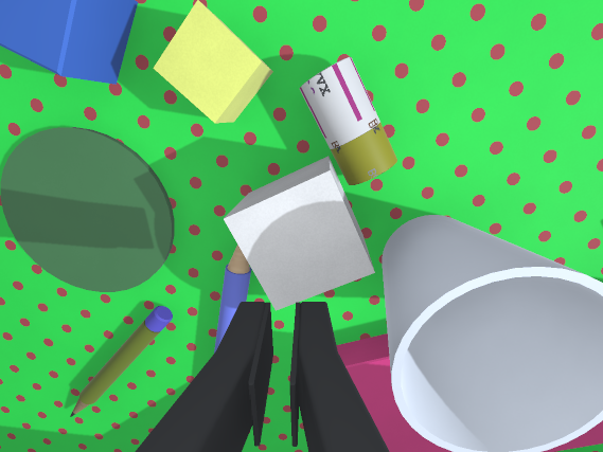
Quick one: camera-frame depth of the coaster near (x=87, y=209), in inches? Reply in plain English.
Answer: The distance between the lens and the coaster near (x=87, y=209) is 7.3 inches.
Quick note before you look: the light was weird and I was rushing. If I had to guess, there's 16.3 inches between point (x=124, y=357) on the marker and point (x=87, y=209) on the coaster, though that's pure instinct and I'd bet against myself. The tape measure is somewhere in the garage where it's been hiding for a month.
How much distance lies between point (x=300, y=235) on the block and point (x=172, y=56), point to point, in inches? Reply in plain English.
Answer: Going straight from point (x=300, y=235) on the block to point (x=172, y=56) covers 3.4 inches.
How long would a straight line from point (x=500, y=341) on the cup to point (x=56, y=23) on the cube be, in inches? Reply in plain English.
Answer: The direct distance between point (x=500, y=341) on the cup and point (x=56, y=23) on the cube works out to 8.8 inches.
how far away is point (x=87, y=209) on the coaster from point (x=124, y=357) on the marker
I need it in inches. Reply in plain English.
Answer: From point (x=124, y=357) on the marker to point (x=87, y=209) on the coaster it is 3.7 inches.
